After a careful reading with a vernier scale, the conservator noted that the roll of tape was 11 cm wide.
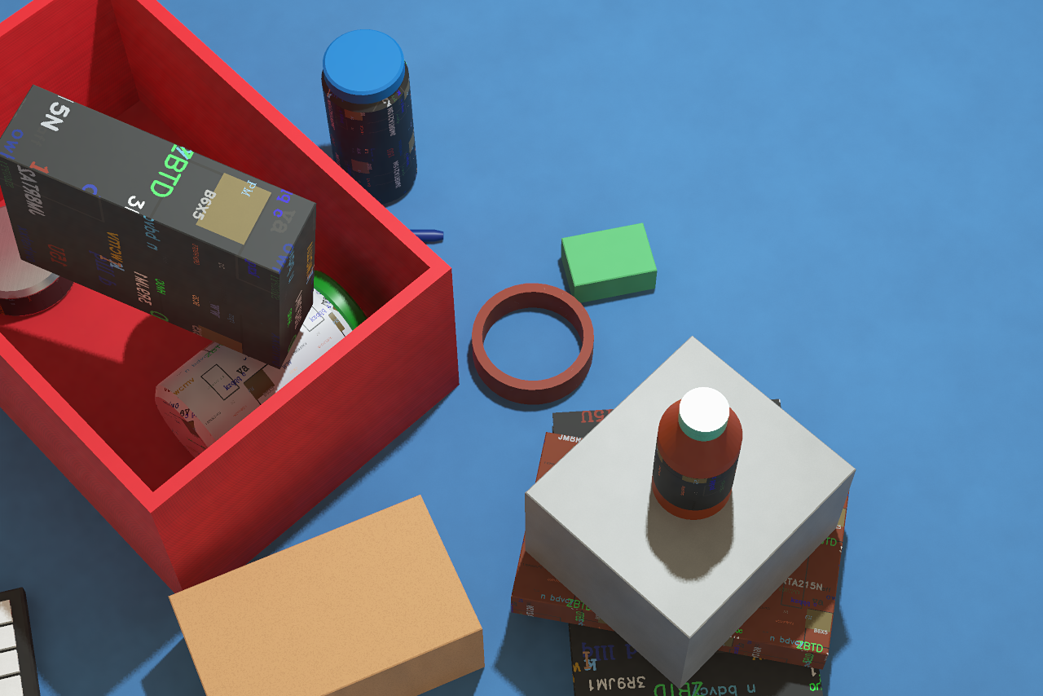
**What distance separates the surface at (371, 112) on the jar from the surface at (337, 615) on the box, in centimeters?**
I get 45 cm.

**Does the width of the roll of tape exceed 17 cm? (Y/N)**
N

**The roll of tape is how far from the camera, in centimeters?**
183 cm from the camera.

